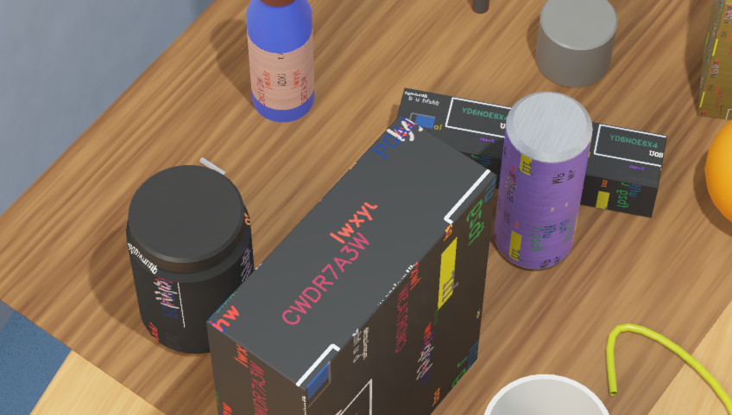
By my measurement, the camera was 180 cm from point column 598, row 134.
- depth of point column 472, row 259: 155.6 cm
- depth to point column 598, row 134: 180 cm
